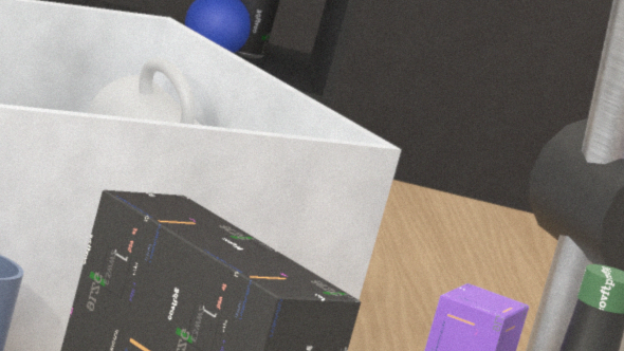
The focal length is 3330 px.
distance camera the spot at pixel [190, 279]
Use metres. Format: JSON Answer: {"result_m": 1.74}
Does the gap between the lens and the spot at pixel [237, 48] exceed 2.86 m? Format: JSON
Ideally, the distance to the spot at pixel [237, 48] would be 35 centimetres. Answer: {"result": true}
